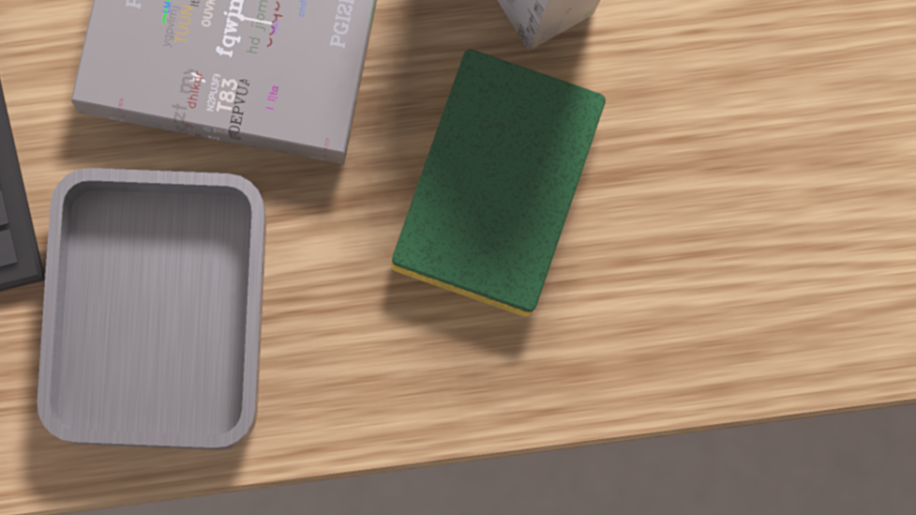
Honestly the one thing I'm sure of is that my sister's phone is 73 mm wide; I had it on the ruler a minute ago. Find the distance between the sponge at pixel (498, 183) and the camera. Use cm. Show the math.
Actual span ≈ 7.0 cm
Opposite edges: (427, 158), (569, 207)
Span in pixels = √((569 − 427)² + (207 − 158)²) = 150 px
Focal length ≈ 2230 px
Depth = focal length × actual span / span in pixels = 2230 × 7.0 / 150 = 104.1 cm
